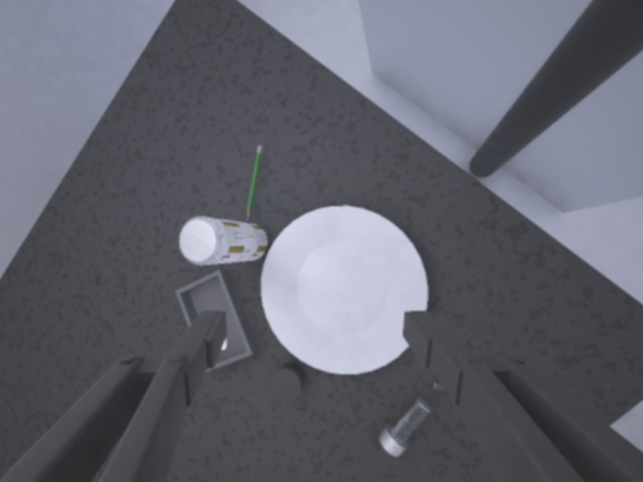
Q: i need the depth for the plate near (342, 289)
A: 447 mm
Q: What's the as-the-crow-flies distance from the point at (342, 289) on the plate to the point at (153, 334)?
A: 321 mm
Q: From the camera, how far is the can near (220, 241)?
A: 351 mm
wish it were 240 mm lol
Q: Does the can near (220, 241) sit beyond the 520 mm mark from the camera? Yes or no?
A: No
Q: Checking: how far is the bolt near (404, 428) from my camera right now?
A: 407 mm
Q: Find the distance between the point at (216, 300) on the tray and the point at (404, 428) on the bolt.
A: 305 mm
